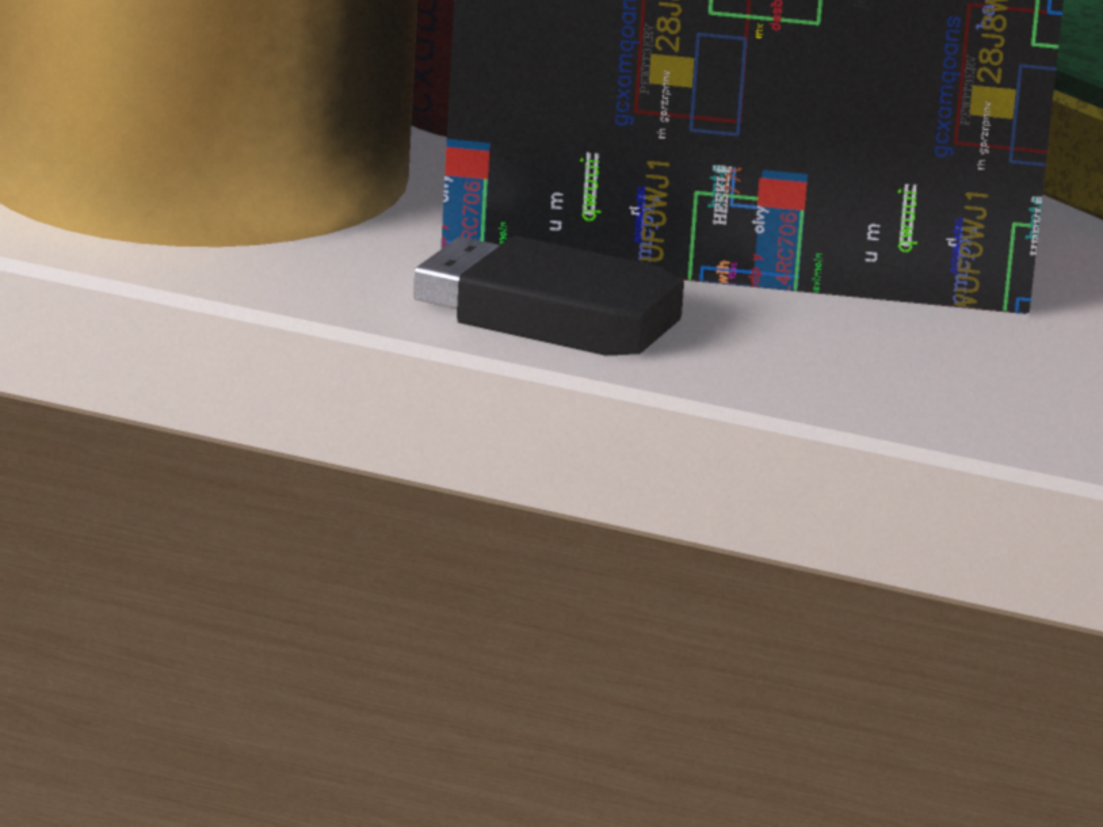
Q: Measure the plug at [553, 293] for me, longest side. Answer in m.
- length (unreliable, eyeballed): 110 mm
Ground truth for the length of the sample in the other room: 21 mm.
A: About 0.052 meters
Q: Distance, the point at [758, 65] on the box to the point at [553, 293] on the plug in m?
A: About 0.064 meters
